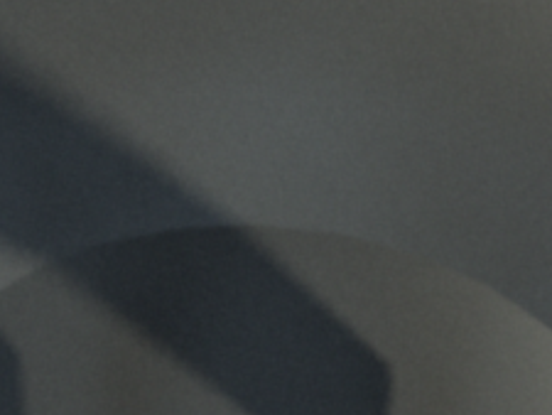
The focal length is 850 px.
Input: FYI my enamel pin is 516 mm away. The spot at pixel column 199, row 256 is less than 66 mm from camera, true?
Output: no
